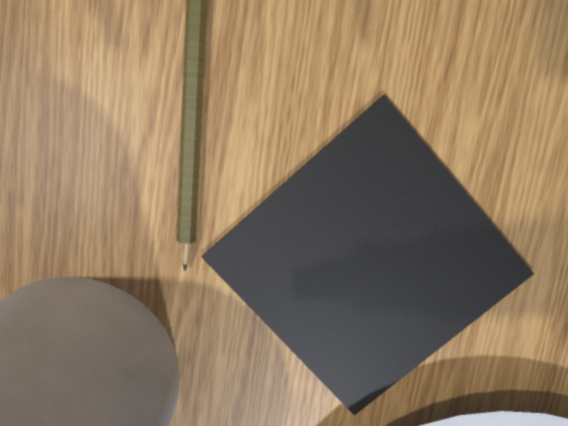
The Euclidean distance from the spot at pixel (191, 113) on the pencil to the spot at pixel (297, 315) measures 9 cm.
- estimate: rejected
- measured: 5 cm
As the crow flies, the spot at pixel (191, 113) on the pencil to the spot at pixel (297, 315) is 5 cm.
